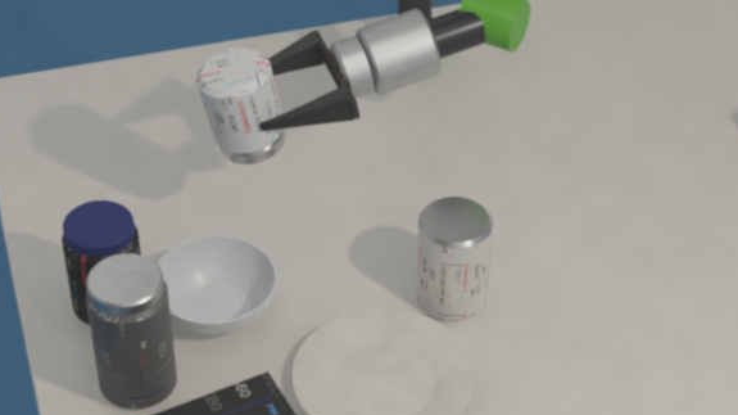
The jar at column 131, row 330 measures 0.07 m across.
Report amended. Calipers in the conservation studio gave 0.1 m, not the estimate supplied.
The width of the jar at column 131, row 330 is 0.1 m.
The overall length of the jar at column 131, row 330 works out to 0.21 m.
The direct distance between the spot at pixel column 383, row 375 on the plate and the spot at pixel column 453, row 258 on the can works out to 0.18 m.
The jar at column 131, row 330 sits 2.1 m from the camera.
